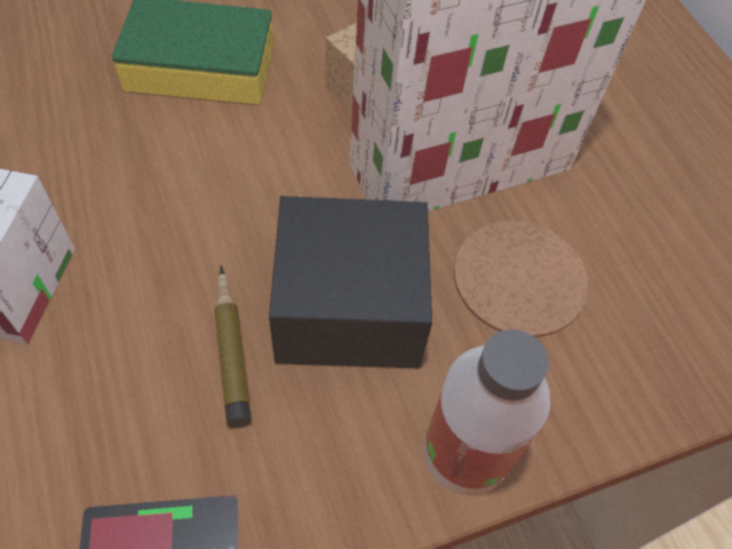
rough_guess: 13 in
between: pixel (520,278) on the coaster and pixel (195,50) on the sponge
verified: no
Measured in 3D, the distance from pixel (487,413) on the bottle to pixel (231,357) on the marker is 7 in.
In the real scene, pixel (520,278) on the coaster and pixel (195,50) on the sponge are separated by 11.8 in, point to point.
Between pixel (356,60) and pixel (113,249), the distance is 8.3 in.
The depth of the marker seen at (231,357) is 17.7 in.
